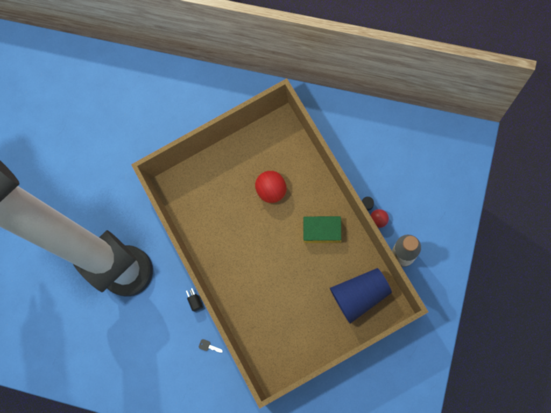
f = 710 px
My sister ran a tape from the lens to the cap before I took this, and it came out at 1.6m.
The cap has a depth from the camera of 1.6m.
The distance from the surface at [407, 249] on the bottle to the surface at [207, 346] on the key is 0.5m.
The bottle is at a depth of 1.4m.
